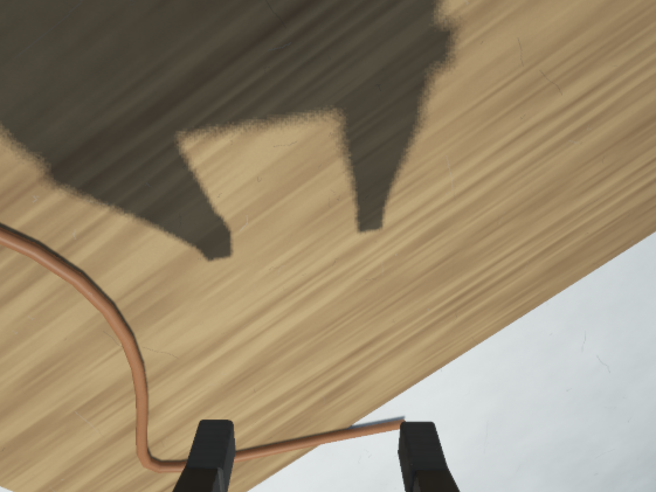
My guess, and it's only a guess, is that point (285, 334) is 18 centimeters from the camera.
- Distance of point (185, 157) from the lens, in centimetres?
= 16.9
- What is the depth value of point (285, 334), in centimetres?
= 22.7
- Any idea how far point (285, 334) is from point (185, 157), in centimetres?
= 9.8
